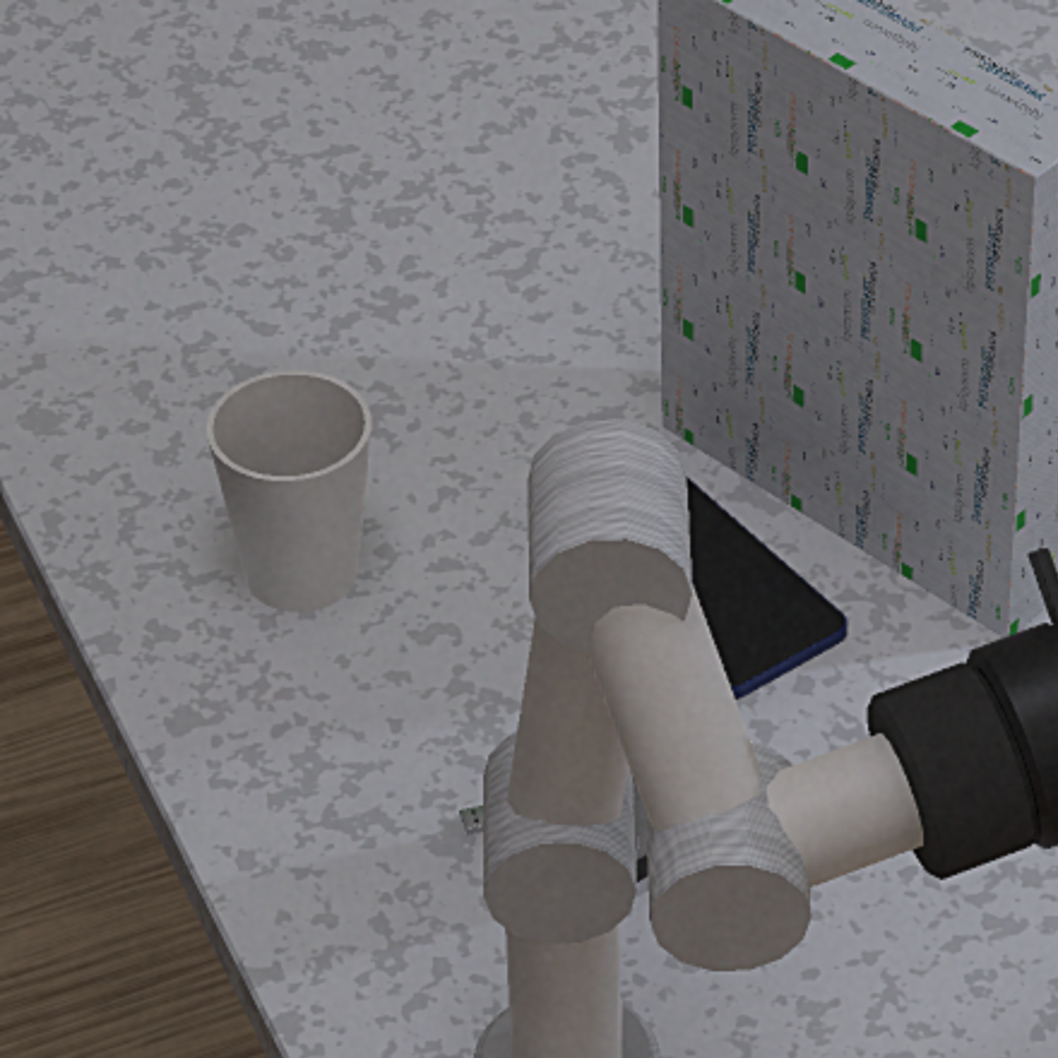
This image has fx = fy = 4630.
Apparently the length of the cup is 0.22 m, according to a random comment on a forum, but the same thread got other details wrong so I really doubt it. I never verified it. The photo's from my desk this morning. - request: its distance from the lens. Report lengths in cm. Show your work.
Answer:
Physical size: about 11.1 cm
Edge pixels: (272, 607), (294, 370)
Size in the image = sqrt((294 - 272)^2 + (607 - 370)^2) = 238 px
Distance from the camera = focal length * physical size / size in the image = 4630 * 11.1 / 238 = 215.9 cm
